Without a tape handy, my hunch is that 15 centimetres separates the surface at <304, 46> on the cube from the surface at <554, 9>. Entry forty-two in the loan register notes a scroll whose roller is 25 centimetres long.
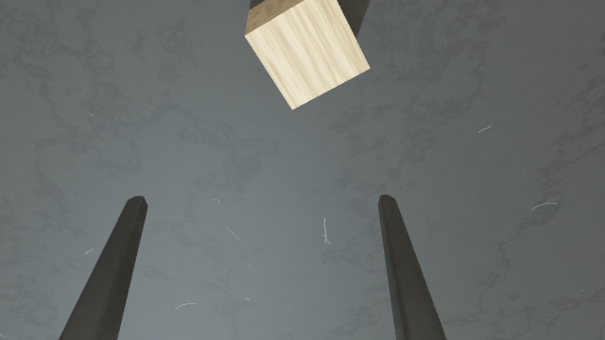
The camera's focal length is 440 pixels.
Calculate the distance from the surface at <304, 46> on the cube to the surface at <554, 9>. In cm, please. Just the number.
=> 12
